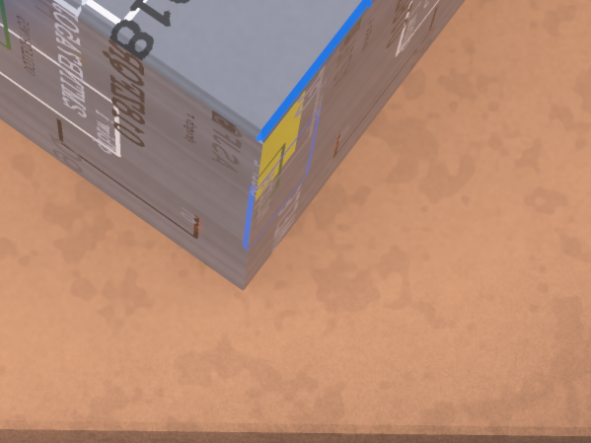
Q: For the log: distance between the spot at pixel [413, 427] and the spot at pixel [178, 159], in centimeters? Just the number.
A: 4.3
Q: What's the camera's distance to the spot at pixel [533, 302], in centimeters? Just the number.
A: 23.8
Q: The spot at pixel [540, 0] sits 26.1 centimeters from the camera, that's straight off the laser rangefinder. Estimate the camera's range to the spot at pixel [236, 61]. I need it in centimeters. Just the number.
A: 20.3
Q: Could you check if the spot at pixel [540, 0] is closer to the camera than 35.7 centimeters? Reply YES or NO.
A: YES
